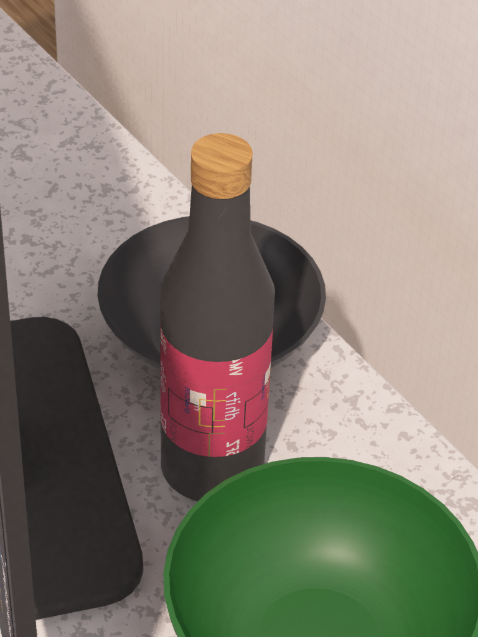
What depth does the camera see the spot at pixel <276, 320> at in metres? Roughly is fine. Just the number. 1.1
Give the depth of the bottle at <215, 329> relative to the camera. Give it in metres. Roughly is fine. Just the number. 0.91
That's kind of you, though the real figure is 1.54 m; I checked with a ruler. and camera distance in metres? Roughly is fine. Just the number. 1.54
